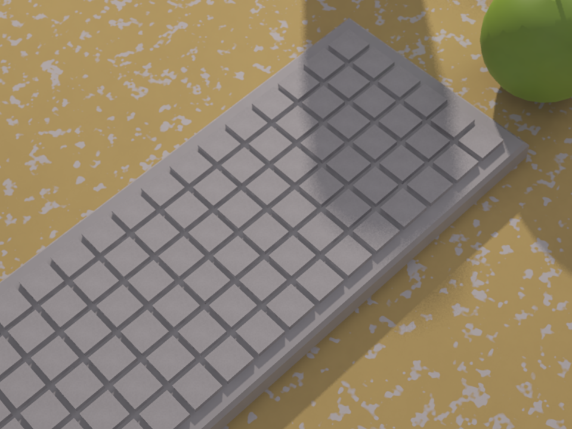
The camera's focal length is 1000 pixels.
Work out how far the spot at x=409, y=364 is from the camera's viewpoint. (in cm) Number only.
46.1

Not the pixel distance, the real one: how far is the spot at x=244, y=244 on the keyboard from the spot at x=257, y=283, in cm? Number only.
2.2

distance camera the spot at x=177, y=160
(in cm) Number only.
51.4

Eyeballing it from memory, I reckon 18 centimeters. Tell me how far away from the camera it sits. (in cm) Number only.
51.4

